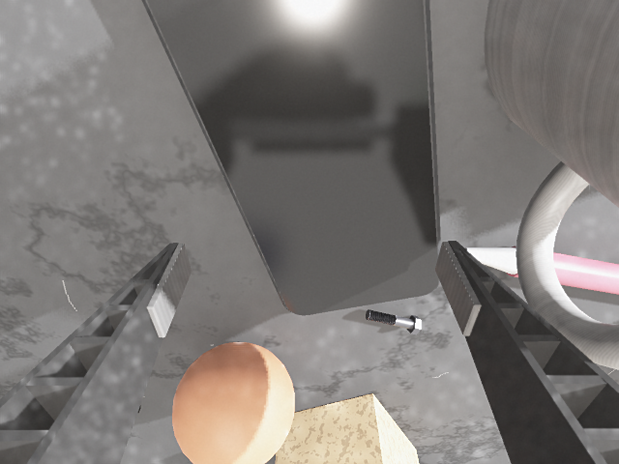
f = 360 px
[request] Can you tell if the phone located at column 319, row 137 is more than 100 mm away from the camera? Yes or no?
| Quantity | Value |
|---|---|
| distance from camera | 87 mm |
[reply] No.
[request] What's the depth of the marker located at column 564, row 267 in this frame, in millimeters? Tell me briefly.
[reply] That's 111 mm.
